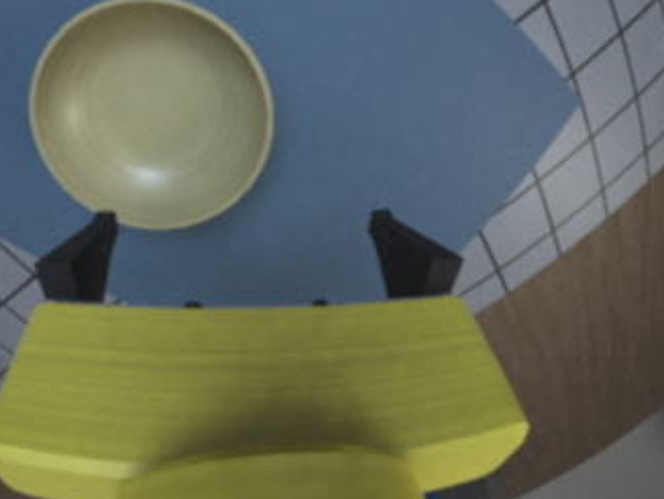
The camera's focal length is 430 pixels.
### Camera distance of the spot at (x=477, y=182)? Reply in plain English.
About 0.298 m from the camera.

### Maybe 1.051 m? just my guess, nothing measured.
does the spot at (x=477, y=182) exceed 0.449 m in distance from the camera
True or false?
False

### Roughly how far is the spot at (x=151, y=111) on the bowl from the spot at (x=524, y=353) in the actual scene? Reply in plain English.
Estimated: 1.927 m.

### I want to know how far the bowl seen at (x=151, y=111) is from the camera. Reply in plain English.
Roughly 0.22 m.

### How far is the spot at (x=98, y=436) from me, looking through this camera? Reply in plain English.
About 0.072 m from the camera.

